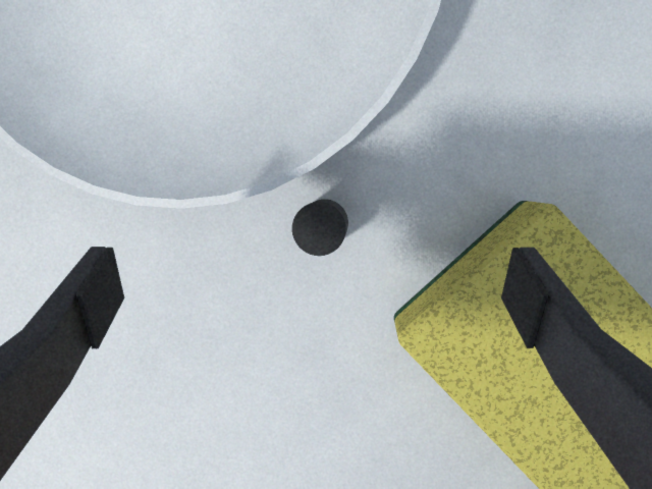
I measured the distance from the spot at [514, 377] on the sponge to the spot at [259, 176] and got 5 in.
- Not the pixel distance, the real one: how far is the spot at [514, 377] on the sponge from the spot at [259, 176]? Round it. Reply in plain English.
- It comes to 5 in.
